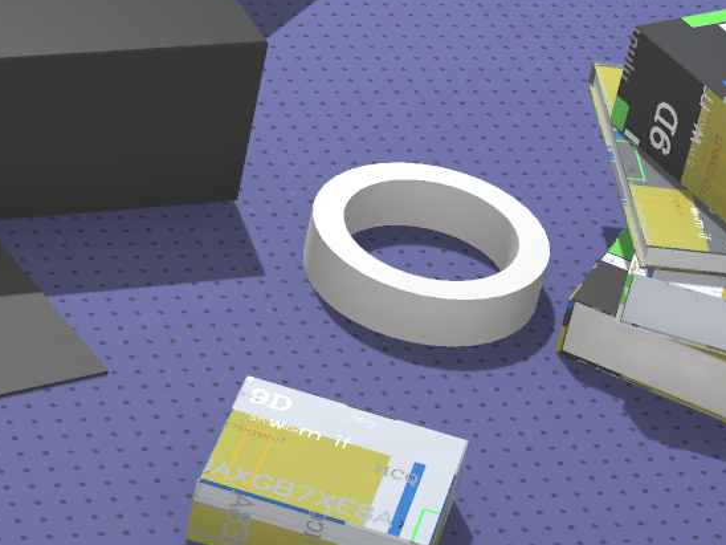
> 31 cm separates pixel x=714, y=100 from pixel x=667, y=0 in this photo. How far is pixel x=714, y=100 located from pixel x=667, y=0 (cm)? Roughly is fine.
31 cm
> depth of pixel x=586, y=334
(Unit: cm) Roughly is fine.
About 140 cm
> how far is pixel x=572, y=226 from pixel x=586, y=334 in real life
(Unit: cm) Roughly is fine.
About 10 cm
